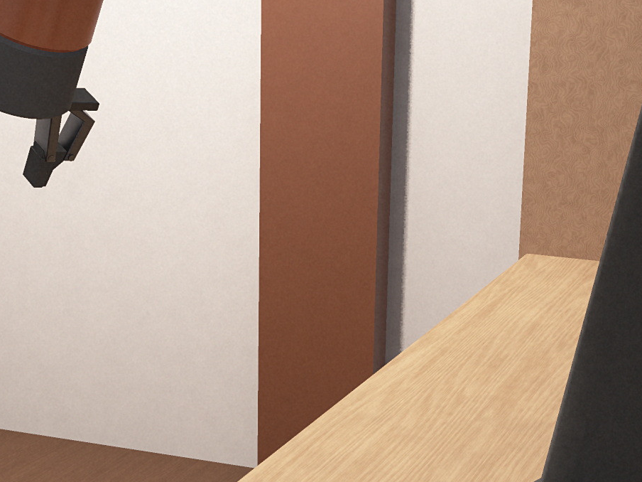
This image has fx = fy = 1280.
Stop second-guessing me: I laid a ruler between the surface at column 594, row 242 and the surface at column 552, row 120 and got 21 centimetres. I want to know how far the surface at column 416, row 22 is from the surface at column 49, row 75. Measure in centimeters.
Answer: 265 centimetres
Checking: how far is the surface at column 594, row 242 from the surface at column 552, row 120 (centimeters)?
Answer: 21 centimetres
